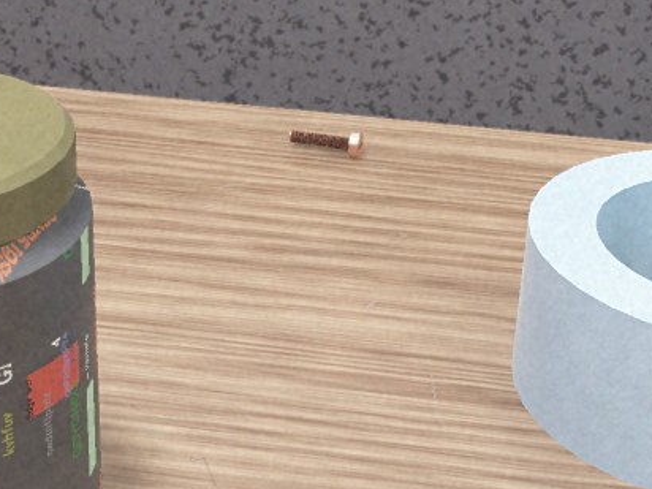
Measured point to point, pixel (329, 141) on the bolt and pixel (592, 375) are 19.5 cm apart.
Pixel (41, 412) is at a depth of 32.3 cm.
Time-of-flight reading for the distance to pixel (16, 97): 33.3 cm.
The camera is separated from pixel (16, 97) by 33.3 cm.
